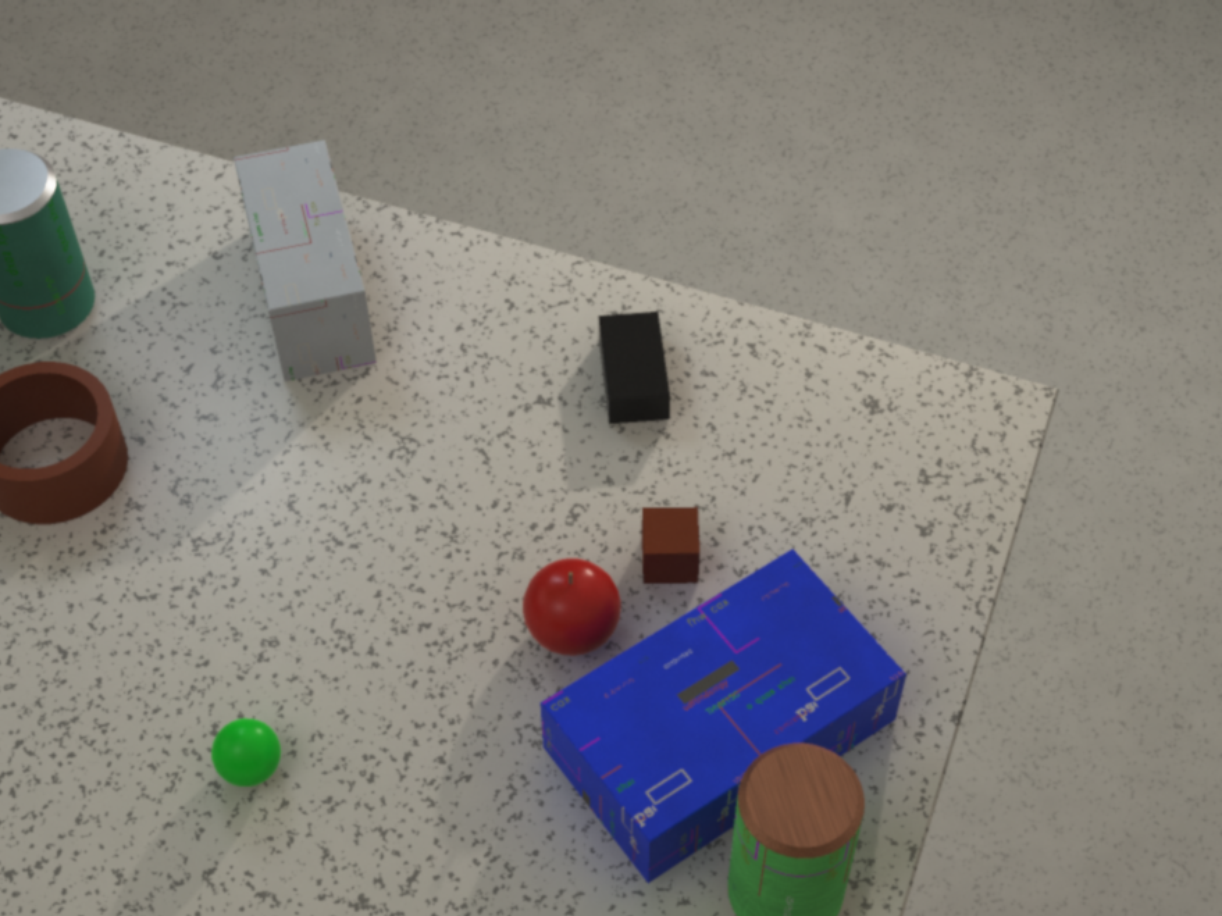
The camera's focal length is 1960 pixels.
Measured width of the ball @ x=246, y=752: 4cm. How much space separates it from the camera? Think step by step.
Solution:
True span ≈ 4.0 cm (as stated)
Edges: (212, 752), (280, 752)
Apparent span = 280 − 212 = 68 px
Depth = focal length × true span / apparent span = 1960 × 4.0 / 68 = 115.3 cm
